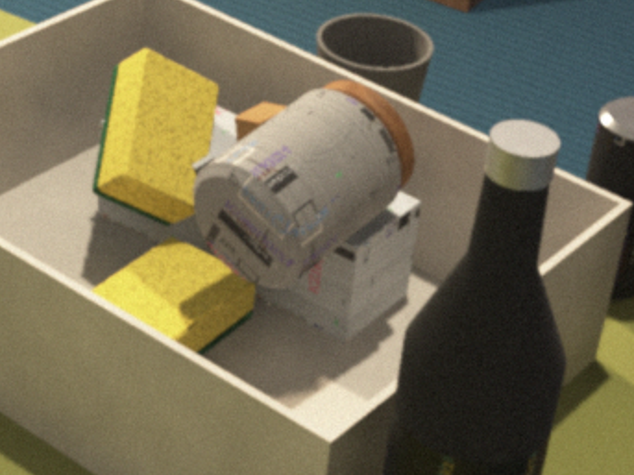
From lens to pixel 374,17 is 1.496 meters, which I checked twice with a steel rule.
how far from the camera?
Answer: 1.496 meters
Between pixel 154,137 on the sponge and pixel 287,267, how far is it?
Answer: 0.192 meters
